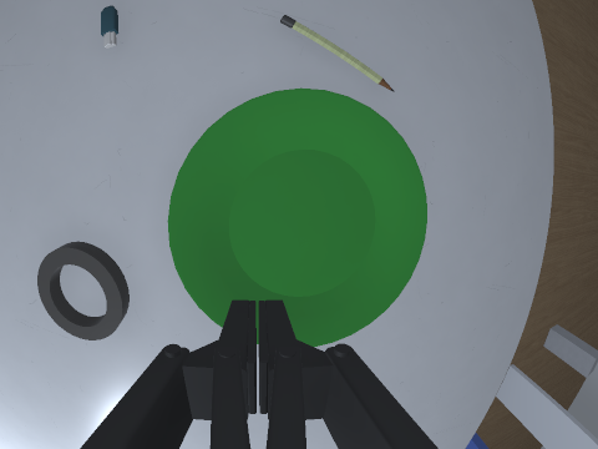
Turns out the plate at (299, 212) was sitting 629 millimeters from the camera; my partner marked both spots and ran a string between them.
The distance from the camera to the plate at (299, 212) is 629 millimeters.
